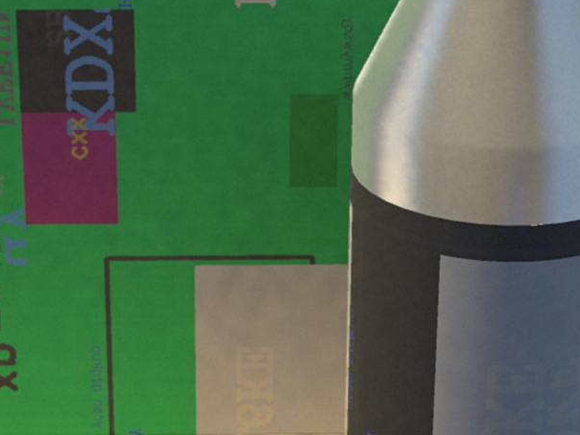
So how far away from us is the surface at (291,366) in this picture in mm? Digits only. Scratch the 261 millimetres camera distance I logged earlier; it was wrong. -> 447
